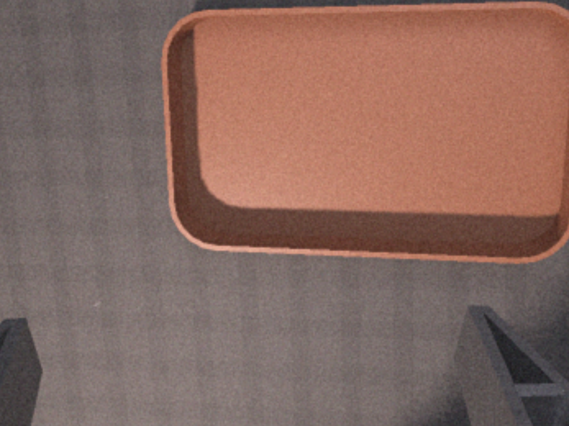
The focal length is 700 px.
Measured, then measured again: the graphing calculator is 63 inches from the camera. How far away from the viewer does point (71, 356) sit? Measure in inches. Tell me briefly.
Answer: The depth is 15 inches.
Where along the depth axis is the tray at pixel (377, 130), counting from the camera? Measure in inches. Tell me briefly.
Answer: Estimated at 13 inches.
